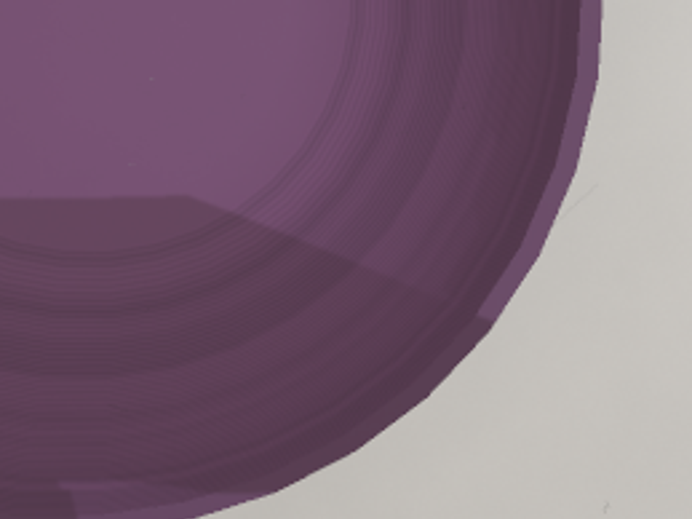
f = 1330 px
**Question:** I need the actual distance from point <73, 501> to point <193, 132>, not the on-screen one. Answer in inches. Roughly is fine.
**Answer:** I get 2 in.

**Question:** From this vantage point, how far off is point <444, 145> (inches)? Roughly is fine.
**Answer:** Looks like 8 in.

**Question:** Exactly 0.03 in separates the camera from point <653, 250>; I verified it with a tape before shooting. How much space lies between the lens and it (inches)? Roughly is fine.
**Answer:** That 0.03 in doesn't fit this picture. I'd estimate 9 in.

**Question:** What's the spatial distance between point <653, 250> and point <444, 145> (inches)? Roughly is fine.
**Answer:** Around 2 in, point to point.

